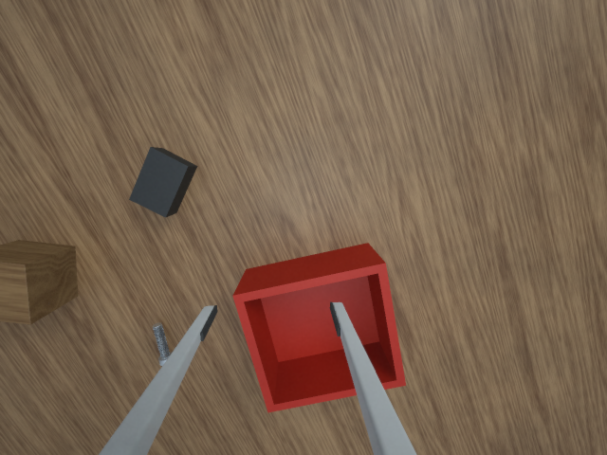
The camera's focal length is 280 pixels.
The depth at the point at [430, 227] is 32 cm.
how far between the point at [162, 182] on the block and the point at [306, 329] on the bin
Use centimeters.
22.8 centimeters
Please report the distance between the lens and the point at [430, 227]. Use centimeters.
32 centimeters
